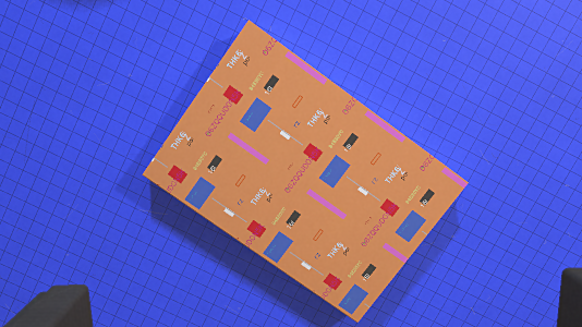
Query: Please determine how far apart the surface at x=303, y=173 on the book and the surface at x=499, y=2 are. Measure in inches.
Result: 8.5 inches
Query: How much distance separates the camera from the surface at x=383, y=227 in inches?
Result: 14.1 inches
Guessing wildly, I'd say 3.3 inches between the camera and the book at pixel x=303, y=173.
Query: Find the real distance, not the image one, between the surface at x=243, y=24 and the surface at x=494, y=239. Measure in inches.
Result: 11.3 inches
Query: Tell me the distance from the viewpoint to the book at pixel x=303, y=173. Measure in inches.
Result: 13.7 inches
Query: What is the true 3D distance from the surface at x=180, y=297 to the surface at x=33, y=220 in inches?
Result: 5.7 inches
